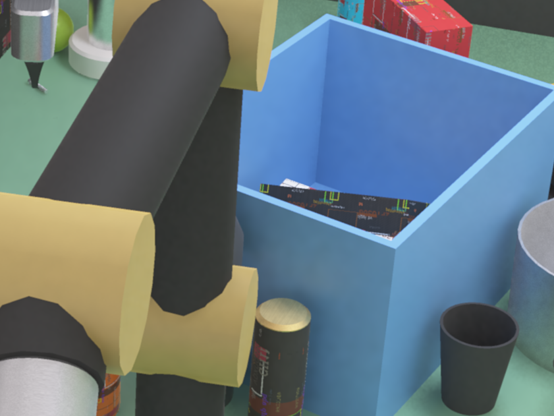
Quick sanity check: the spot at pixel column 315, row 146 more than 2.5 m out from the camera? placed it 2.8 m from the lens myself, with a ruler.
yes
